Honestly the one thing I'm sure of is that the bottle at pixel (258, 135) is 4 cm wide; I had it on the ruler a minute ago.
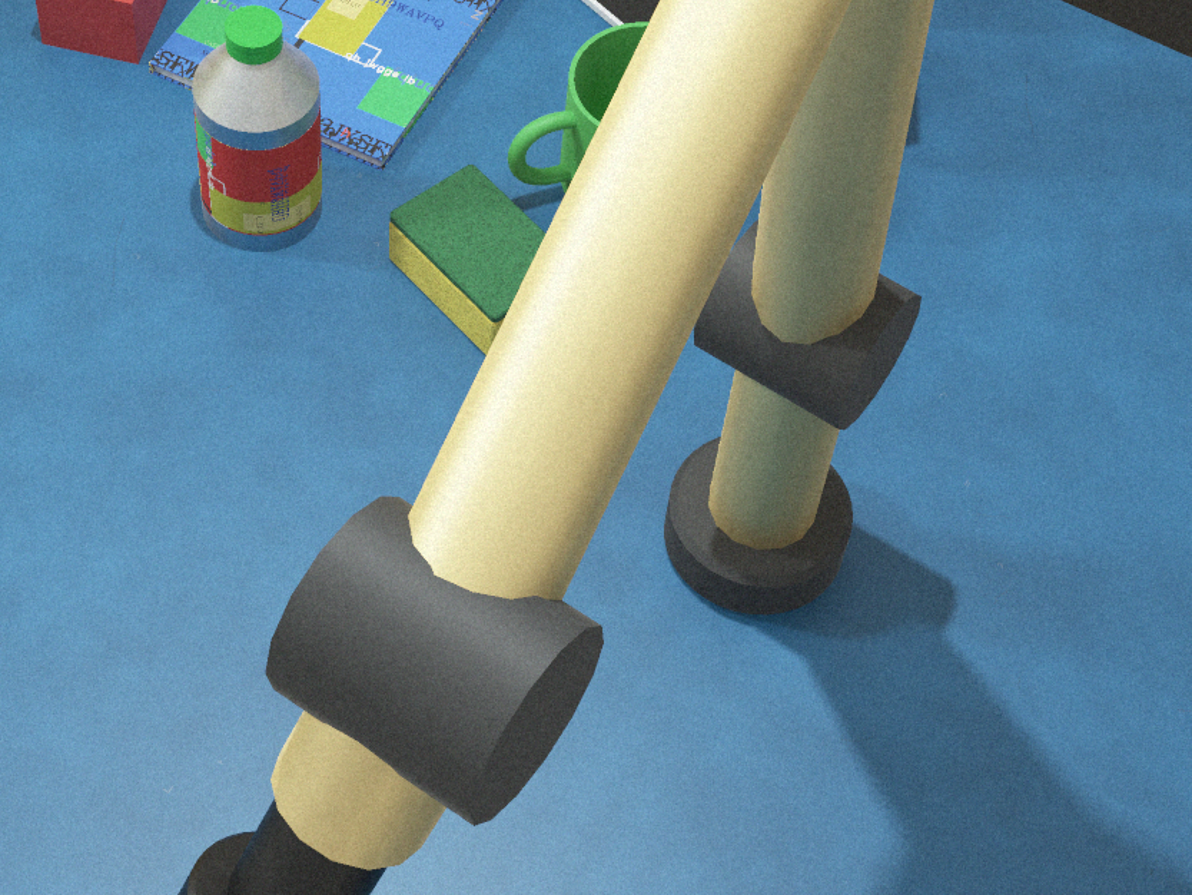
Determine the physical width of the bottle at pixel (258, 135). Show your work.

Real span = 4.0 cm, as given
Answer: 4.0 cm
